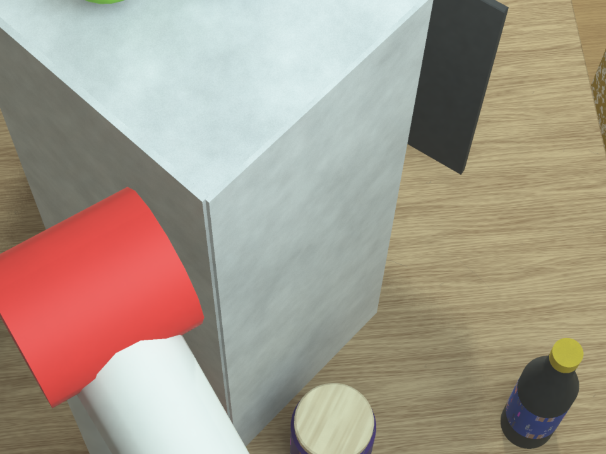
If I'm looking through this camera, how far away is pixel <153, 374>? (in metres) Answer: 0.7 meters
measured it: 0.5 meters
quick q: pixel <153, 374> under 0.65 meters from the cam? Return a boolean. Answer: true
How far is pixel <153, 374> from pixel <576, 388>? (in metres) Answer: 0.53 meters
